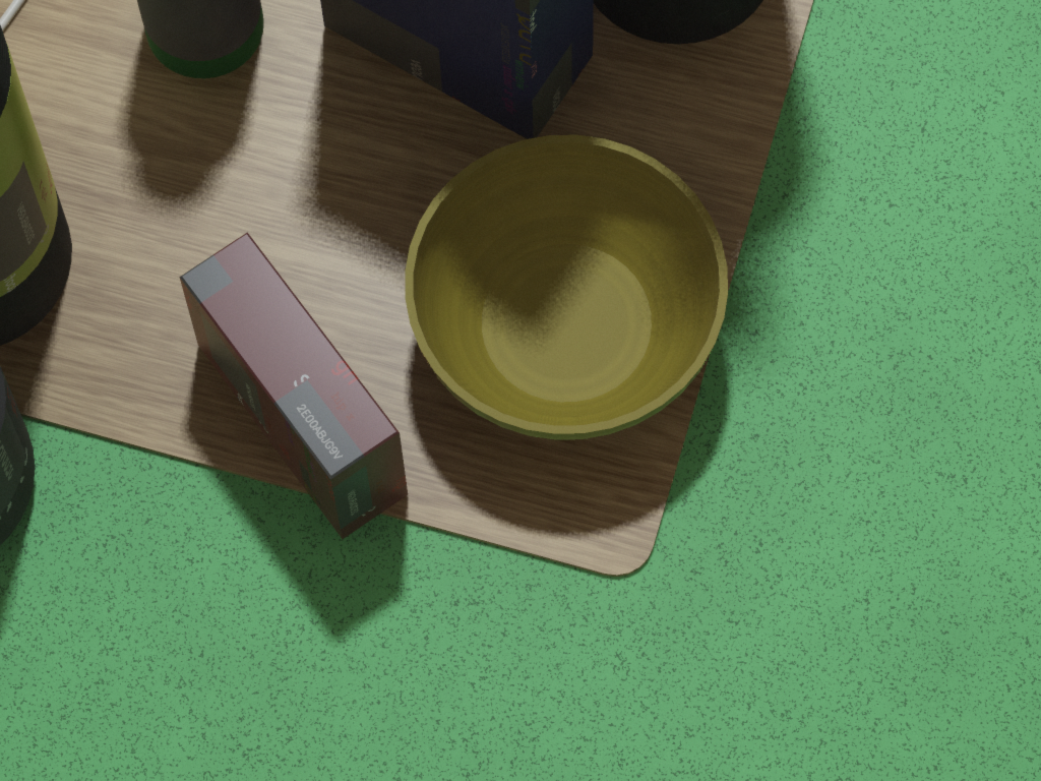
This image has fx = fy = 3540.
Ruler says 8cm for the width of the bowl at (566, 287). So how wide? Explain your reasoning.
Actual size ~ 8.0 cm (your figure)
So the width is 8.0 cm.
